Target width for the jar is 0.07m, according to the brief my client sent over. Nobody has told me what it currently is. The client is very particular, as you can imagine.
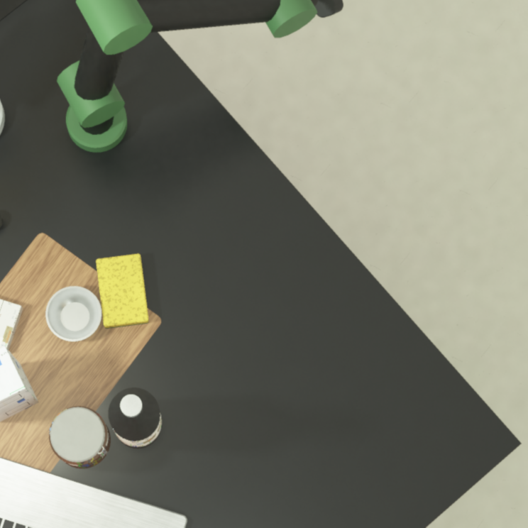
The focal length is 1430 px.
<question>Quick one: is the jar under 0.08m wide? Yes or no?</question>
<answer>no</answer>
